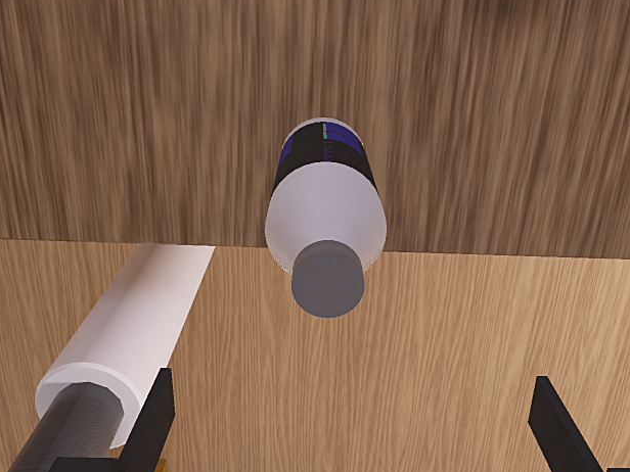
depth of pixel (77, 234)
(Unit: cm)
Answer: About 43.7 centimeters from the camera.
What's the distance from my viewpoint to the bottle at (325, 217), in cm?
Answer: Maybe 25.6 centimeters.
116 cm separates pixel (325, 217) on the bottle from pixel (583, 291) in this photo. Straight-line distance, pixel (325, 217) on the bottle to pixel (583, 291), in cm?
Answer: It comes to 116 centimeters.
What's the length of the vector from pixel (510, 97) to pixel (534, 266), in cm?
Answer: I get 90.8 centimeters.
